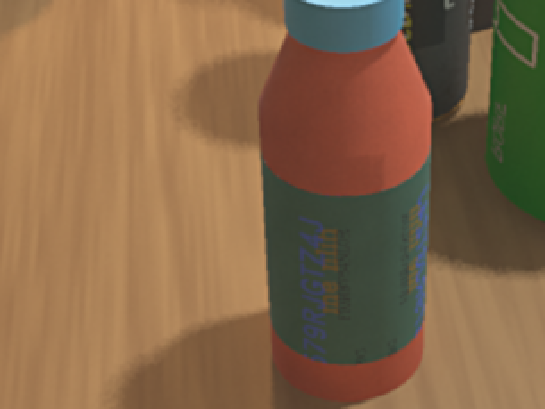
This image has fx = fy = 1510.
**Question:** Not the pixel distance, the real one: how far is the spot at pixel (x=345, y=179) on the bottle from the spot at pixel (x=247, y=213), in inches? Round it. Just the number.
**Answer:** 5

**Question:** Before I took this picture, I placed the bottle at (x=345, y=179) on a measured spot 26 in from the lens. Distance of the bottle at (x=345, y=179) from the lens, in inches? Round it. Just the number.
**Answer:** 26

